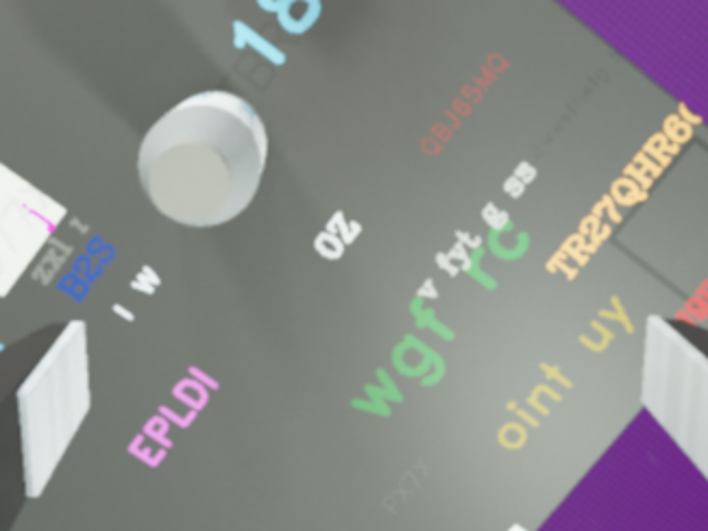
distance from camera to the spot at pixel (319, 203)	424 millimetres
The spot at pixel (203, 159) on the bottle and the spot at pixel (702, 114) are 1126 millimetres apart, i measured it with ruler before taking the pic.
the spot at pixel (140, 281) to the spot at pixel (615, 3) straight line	989 millimetres
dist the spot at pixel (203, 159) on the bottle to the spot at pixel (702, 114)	1126 millimetres
